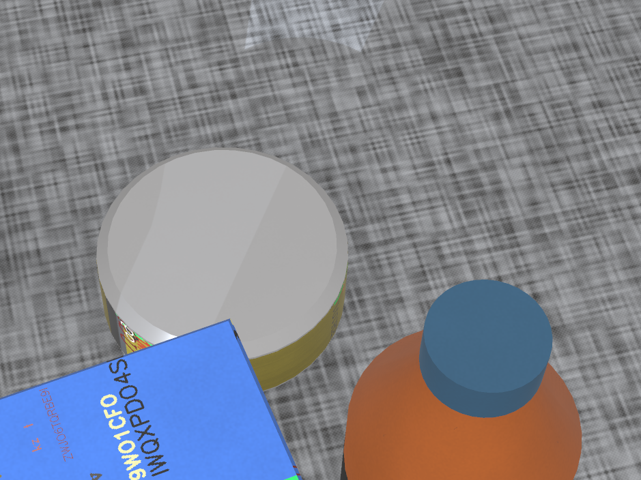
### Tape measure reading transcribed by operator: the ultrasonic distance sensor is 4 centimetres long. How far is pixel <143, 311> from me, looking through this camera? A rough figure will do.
About 52 centimetres

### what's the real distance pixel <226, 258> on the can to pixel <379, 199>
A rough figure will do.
About 8 centimetres

